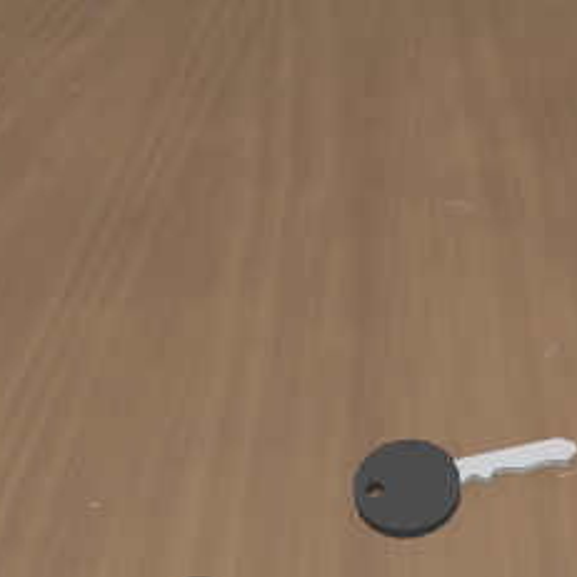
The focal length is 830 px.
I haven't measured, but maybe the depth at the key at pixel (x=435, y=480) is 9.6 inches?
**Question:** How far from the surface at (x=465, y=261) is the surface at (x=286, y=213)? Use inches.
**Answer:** roughly 2.6 inches

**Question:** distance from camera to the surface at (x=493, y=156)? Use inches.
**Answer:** roughly 11.3 inches

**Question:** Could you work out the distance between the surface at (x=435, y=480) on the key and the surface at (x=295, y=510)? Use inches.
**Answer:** roughly 1.3 inches

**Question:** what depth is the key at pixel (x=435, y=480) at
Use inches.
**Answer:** roughly 7.3 inches

